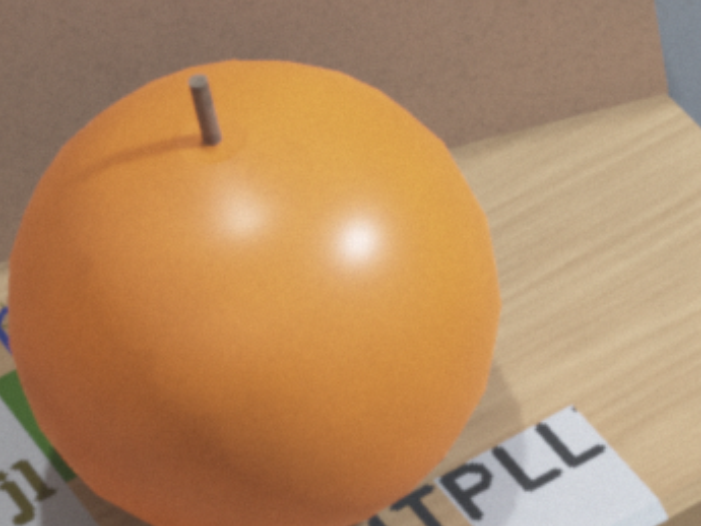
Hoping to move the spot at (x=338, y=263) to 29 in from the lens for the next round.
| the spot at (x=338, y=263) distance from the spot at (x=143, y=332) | 1 in |
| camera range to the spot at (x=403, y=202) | 22.8 in |
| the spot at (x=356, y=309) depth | 22.5 in |
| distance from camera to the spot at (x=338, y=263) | 22.5 in |
